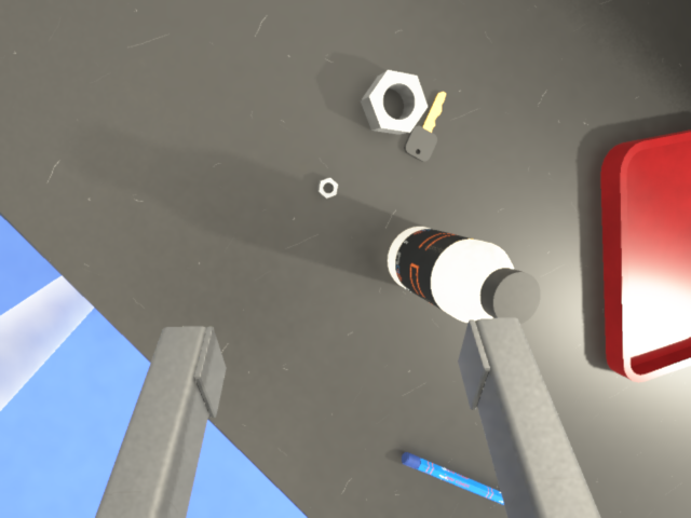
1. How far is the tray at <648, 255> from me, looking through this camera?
The tray at <648, 255> sits about 424 millimeters away.
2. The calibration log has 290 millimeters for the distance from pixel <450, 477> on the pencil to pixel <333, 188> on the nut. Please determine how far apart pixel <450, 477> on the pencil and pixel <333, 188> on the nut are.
According to the information above, 290 millimeters.
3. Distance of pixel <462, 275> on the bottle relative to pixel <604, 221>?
I get 234 millimeters.
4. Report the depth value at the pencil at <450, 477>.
The depth is 415 millimeters.
